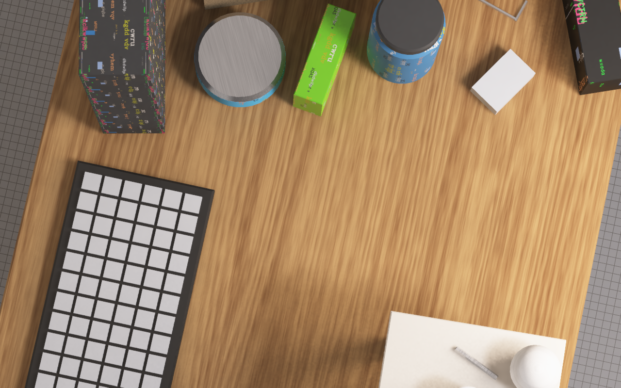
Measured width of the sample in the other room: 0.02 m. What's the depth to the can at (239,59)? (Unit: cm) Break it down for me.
Real span ~ 8.4 cm
Edge pixels: (194, 59), (285, 59)
Span in the image = 285 - 194 = 91 px
Focal length ~ 2280 px
Depth = focal length * real span / span in the image = 2280 * 8.4 / 91 = 210.5 cm
